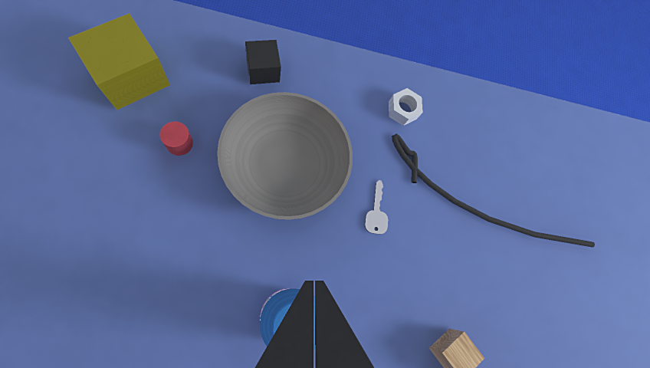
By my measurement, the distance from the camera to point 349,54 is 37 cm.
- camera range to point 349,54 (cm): 37
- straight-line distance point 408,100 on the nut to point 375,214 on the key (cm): 12
